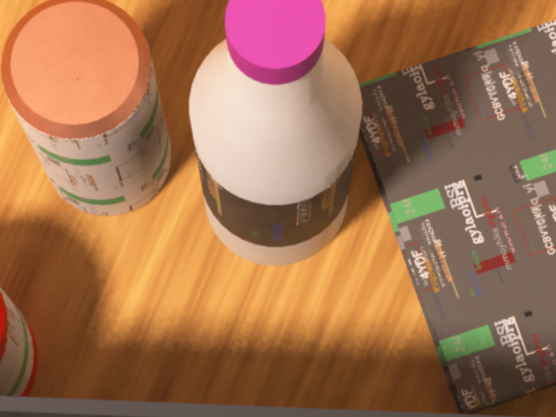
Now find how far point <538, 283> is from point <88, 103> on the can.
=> Just about 21.2 cm.
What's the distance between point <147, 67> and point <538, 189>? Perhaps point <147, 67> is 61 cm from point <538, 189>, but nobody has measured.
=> Just about 19.1 cm.
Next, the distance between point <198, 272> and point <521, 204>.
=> That's roughly 13.7 cm.
